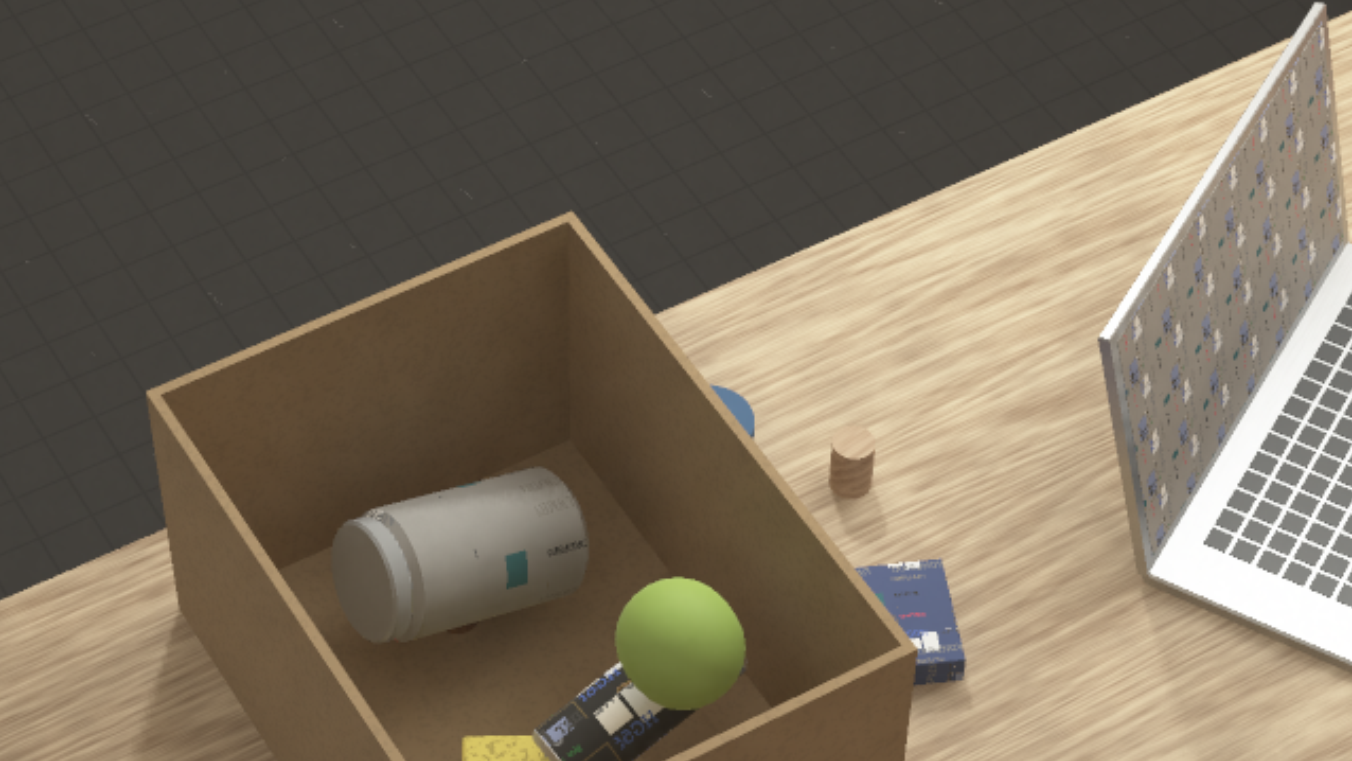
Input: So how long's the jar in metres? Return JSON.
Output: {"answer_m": 0.16}
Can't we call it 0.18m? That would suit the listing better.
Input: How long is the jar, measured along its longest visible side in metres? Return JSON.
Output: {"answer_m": 0.16}
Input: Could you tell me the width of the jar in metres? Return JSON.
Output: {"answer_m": 0.08}
